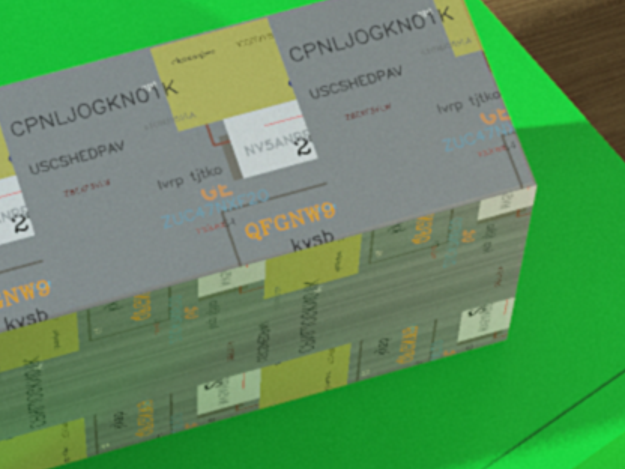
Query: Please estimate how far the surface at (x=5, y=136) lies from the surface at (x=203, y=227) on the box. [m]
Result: Around 0.055 metres.
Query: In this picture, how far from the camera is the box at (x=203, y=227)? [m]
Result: Around 0.836 metres.
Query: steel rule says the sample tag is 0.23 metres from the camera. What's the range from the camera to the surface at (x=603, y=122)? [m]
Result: Around 2.315 metres.
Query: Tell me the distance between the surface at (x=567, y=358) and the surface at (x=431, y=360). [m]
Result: Around 0.037 metres.
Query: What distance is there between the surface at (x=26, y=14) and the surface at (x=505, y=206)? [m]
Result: Around 0.183 metres.
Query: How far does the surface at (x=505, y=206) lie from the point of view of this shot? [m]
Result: Around 0.851 metres.
